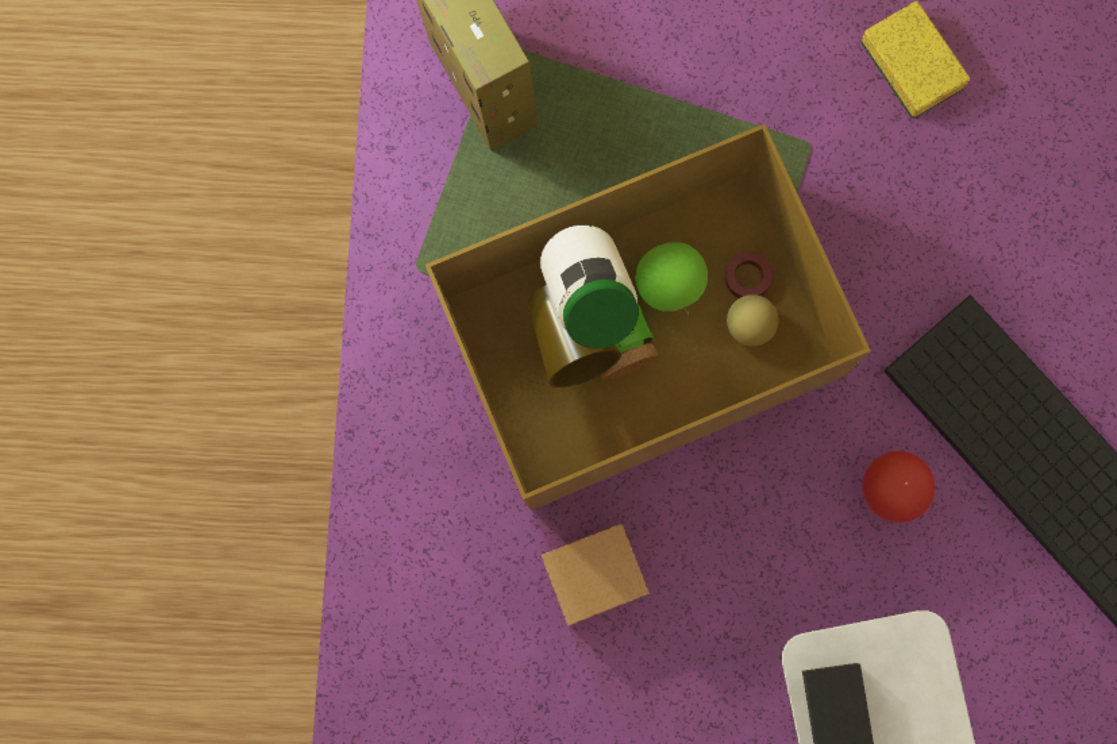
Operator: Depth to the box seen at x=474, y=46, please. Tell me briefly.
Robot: Depth: 1.61 m.
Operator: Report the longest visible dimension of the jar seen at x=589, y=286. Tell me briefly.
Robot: It's about 0.13 m long.
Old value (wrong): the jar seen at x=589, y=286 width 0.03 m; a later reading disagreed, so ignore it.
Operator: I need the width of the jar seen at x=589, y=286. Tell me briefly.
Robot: I'd estimate 0.08 m.
